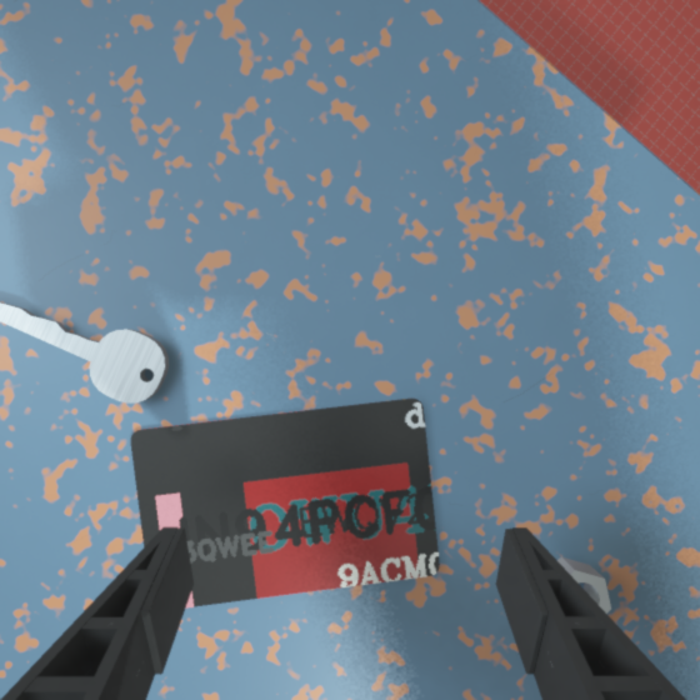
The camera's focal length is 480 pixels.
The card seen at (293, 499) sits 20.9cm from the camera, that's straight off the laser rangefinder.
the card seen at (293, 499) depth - 20.9cm
